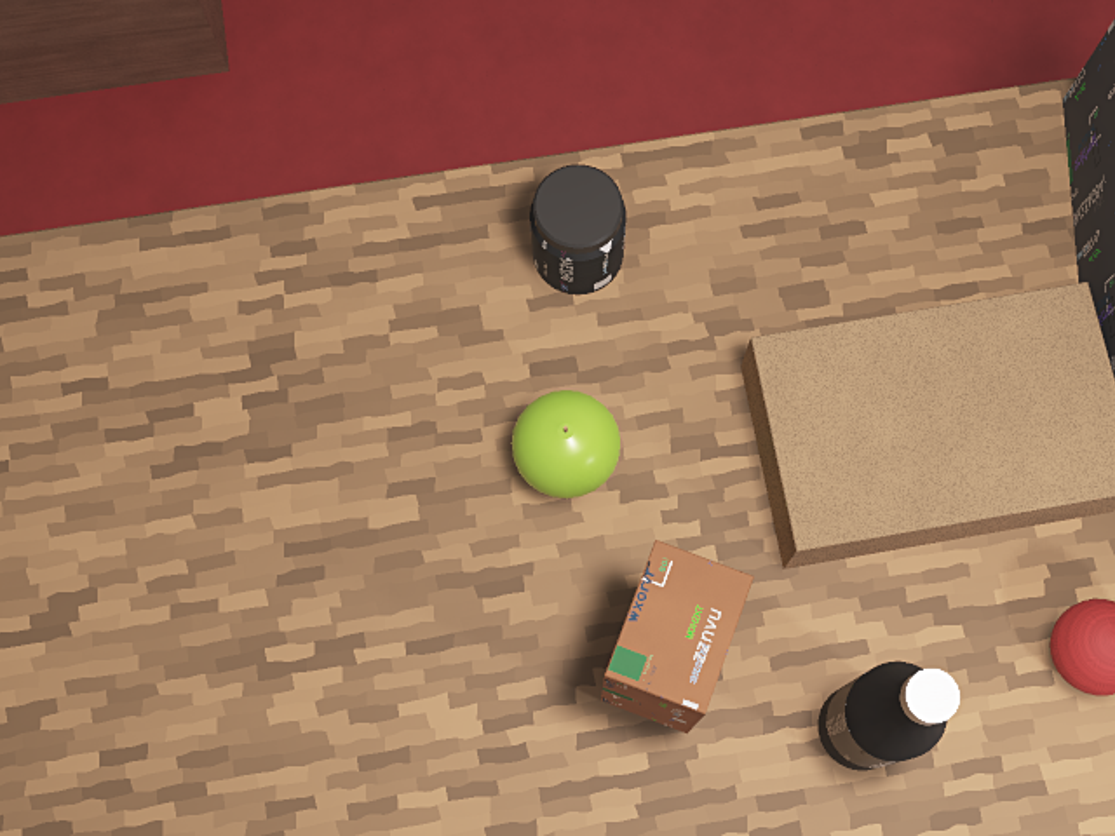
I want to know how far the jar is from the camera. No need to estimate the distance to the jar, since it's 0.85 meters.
0.85 meters

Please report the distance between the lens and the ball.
approx. 0.816 meters

